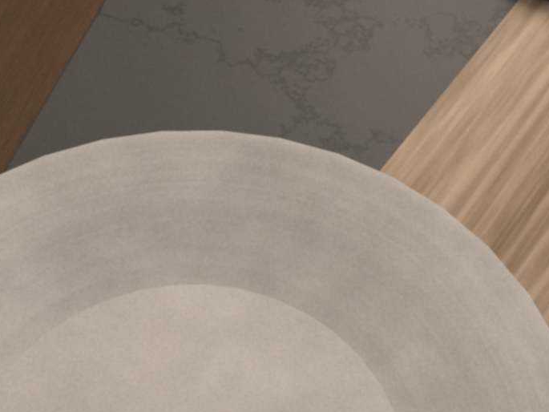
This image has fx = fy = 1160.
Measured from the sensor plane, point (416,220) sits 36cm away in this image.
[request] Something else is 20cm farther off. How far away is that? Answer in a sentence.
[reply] That comes to 56cm.
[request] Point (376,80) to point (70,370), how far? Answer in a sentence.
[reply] The Euclidean distance from point (376,80) to point (70,370) measures 16cm.
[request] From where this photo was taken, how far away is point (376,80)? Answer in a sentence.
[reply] In camera coordinates, point (376,80) has a depth of 42cm.
